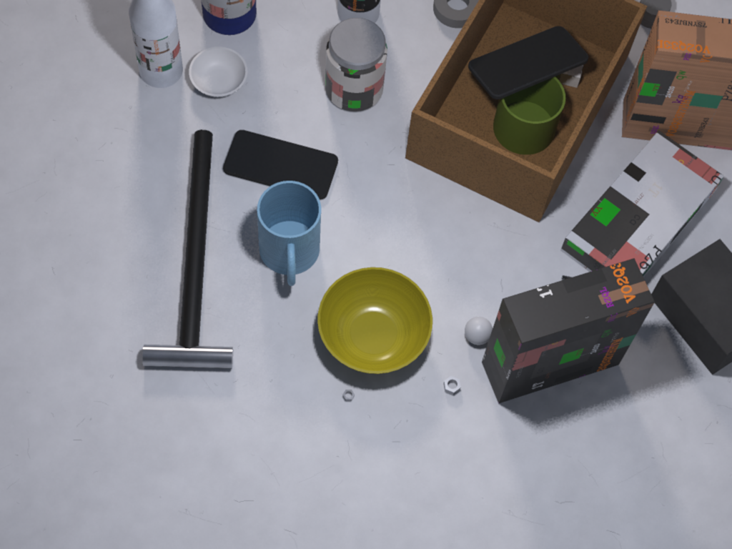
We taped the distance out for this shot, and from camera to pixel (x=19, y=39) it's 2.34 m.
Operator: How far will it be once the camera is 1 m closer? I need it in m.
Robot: 1.34 m
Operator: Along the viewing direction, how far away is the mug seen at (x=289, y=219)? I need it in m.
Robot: 2.21 m
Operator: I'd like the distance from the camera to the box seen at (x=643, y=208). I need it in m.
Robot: 2.21 m
